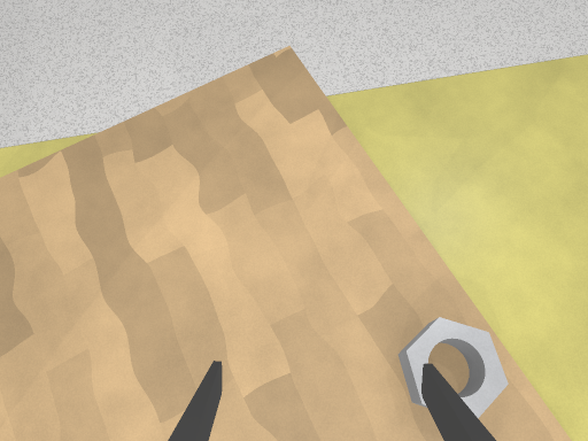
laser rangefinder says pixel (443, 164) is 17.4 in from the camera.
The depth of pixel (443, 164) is 17.4 in.
